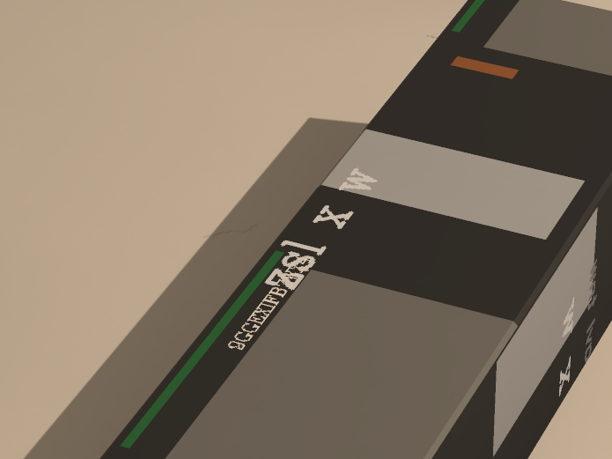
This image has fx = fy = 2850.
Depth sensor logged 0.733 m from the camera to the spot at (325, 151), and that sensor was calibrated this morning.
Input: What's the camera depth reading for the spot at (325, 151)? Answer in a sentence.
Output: The spot at (325, 151) has a depth from the camera of 0.733 m.
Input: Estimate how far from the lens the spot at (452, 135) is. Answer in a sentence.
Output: Along the camera's viewing axis, the spot at (452, 135) is 0.655 m out.
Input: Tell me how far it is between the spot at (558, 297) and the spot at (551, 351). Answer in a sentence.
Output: The vector from the spot at (558, 297) to the spot at (551, 351) has a length of 0.013 m.
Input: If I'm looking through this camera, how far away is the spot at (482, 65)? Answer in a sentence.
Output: The distance between the lens and the spot at (482, 65) is 0.68 m.
